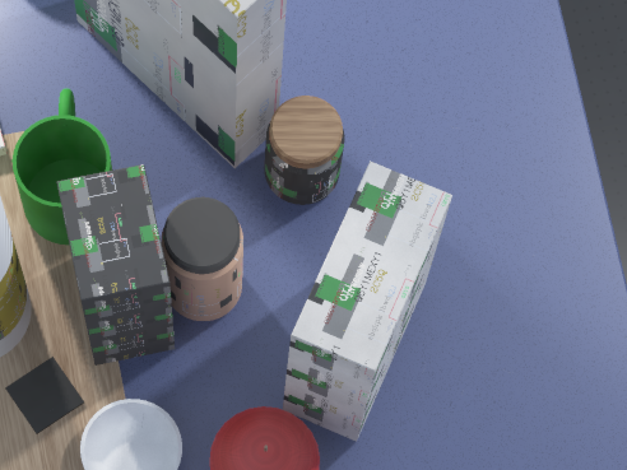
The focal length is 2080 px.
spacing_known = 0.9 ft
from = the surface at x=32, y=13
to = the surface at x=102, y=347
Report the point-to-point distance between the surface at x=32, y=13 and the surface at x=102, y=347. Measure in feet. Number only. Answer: 0.9
